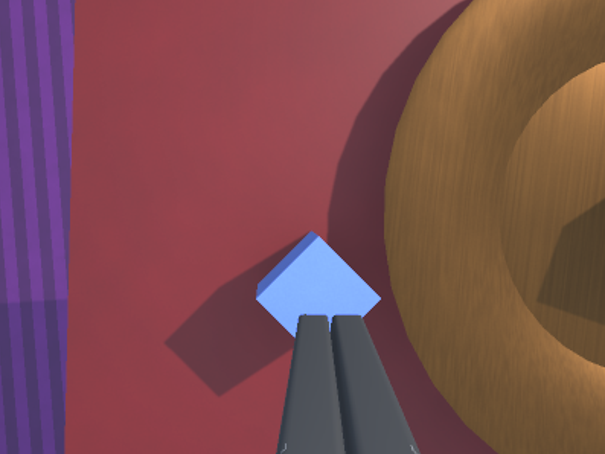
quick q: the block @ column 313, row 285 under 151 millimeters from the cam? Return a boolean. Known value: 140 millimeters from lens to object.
True

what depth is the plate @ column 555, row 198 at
165 millimeters

